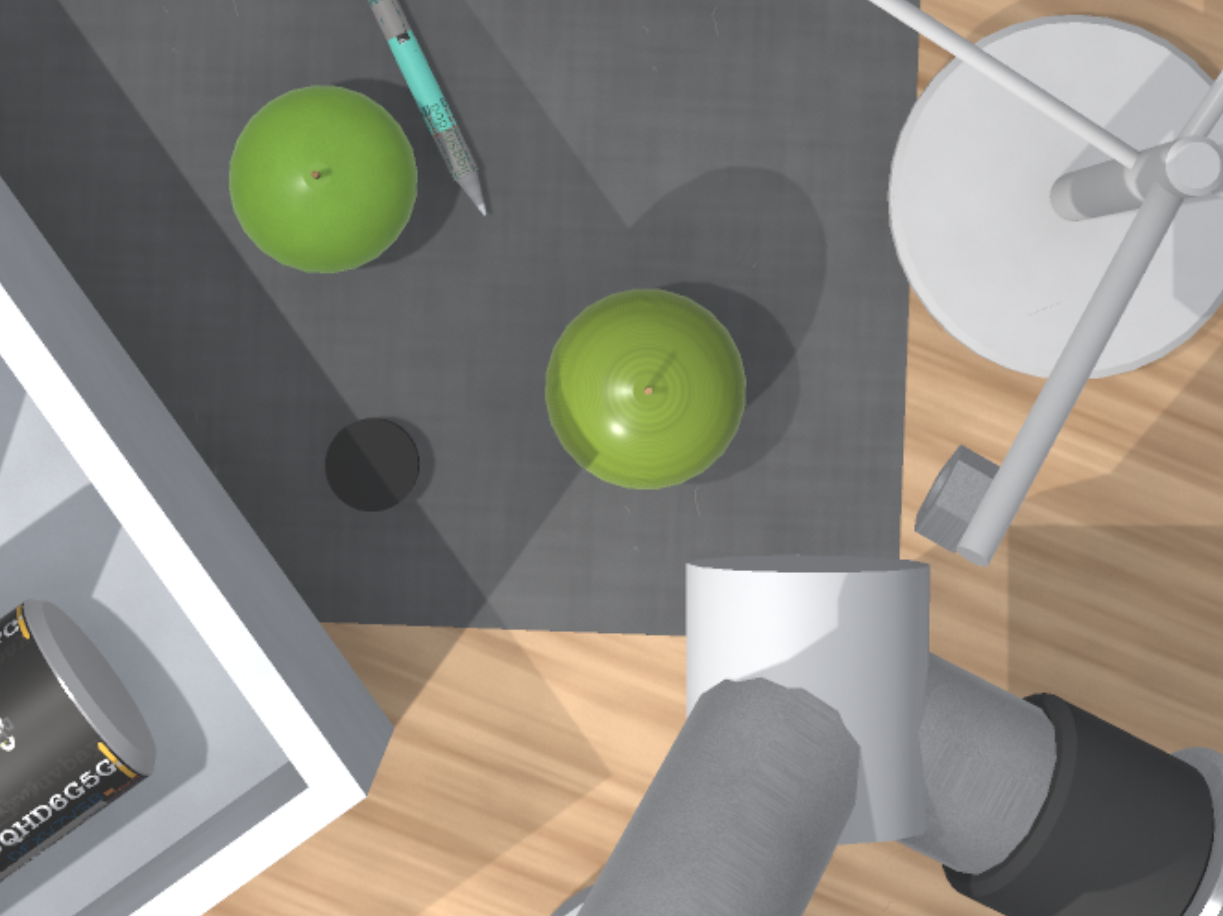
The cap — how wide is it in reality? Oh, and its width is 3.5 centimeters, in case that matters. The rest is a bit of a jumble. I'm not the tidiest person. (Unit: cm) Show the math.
Physical size = 3.5 cm (your figure)
Answer: 3.5 cm
